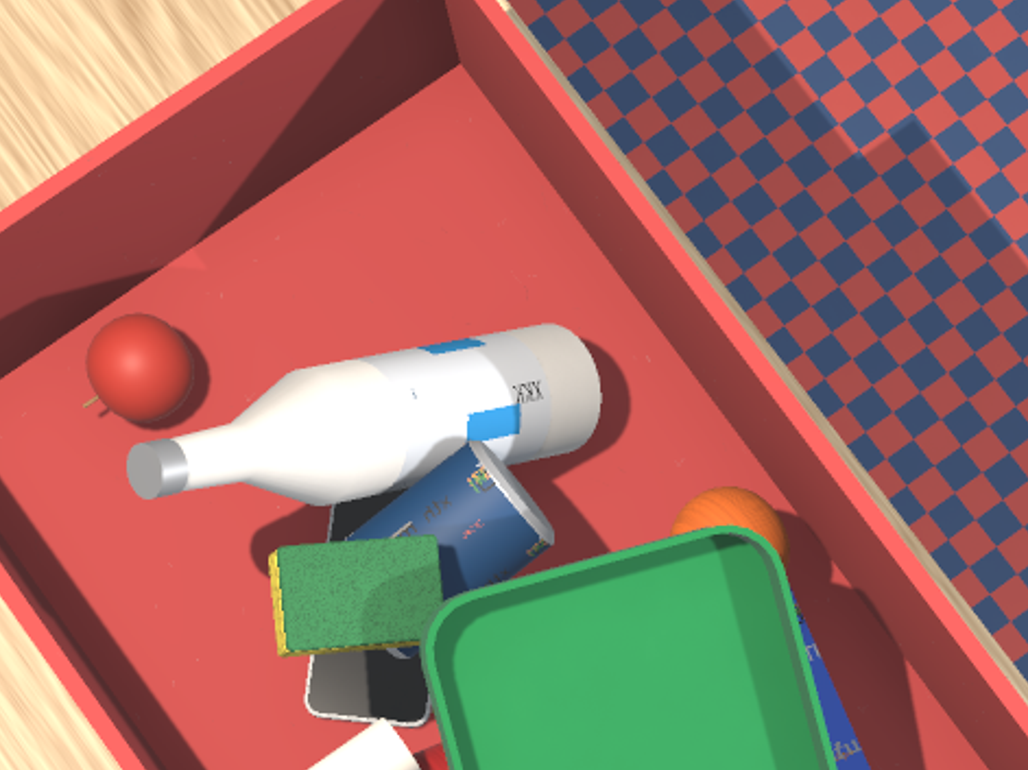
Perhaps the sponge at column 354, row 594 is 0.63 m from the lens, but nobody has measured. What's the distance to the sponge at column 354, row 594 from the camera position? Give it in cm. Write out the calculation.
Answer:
Actual size ≈ 9.0 cm
Edge pixels: (274, 602), (442, 588)
Apparent size = √((442 − 274)² + (602 − 588)²) = 169 px
Focal length ≈ 4010 px
Depth = focal length × actual size / apparent size = 4010 × 9.0 / 169 = 213.6 cm
